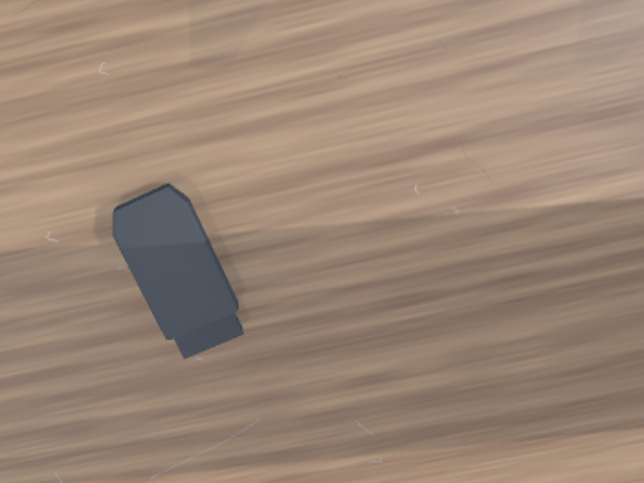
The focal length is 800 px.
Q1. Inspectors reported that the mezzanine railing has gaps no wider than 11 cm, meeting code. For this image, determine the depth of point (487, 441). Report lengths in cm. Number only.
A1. 25.2

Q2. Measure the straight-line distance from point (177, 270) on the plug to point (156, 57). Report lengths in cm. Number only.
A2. 5.7

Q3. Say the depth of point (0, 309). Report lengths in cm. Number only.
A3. 21.8

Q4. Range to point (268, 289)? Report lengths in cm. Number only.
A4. 22.8

